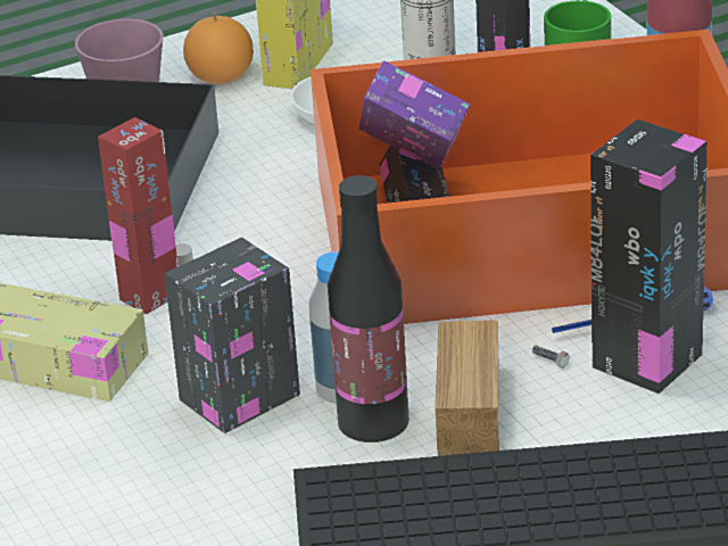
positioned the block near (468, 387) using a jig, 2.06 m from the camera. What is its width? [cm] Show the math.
Depth = 206.0 cm (given)
Opposite edges: (436, 387), (498, 387)
Apparent span = 498 − 436 = 62 px
Focal length ≈ 2530 px
True span = depth × apparent span ÷ focal length = 206.0 × 62 ÷ 2530 = 5.0 cm
